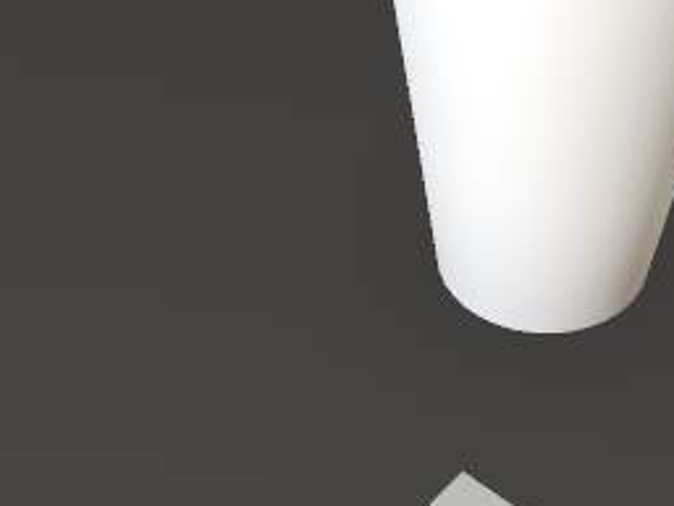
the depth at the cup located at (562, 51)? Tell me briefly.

0.19m, roughly.

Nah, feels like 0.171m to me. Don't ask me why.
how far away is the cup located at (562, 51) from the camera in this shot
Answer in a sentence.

I'd say 0.19m.

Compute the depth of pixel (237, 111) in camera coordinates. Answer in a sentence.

The depth is 0.325m.

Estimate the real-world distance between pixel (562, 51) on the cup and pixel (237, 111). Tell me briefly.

Roughly 0.152m in a straight line.

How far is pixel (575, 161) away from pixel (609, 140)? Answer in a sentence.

I get 0.008m.

